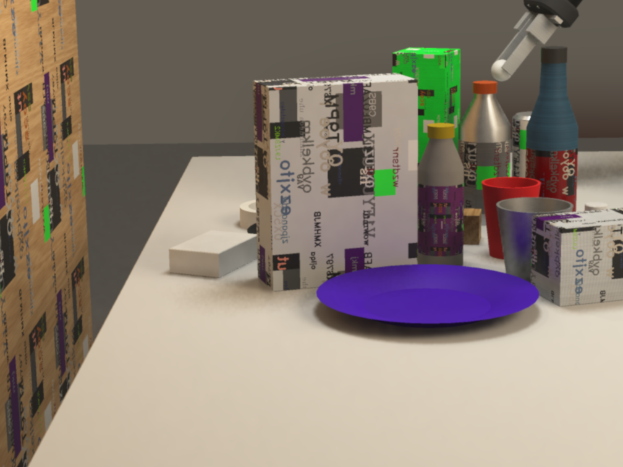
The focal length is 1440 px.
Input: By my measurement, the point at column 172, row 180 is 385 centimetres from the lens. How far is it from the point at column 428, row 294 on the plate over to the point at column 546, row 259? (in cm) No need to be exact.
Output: ~9 centimetres
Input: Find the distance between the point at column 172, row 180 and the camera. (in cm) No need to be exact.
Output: 385 centimetres
